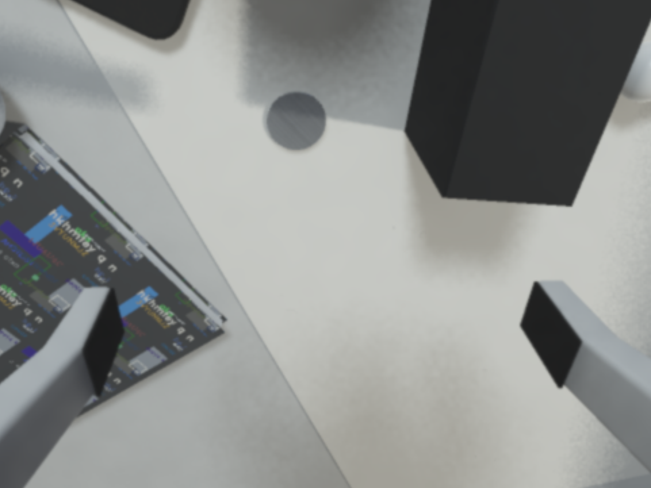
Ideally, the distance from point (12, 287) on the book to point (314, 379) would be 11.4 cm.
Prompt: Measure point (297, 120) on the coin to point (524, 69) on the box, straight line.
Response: Approximately 9.5 cm.

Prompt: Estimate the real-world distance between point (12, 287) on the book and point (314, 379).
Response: Approximately 17.3 cm.

